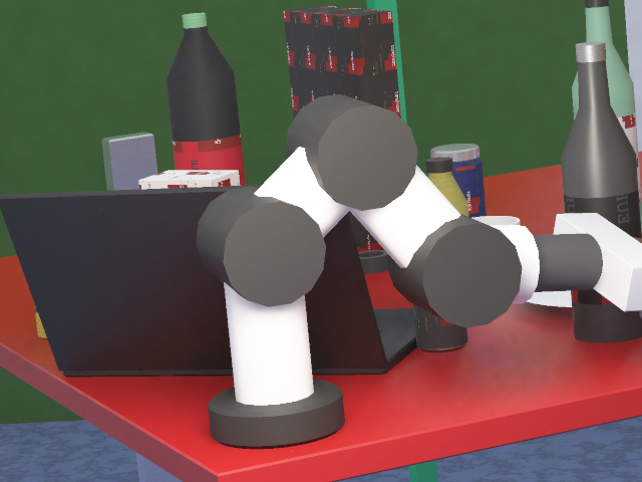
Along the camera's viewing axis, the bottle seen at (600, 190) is 2.45 m out.
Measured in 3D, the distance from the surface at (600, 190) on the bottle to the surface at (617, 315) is 0.13 m.
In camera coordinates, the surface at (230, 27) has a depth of 5.85 m.
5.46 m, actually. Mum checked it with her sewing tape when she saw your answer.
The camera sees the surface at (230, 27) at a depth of 5.46 m.
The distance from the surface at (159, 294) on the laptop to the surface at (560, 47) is 3.19 m.
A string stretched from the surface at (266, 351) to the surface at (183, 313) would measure 0.25 m.
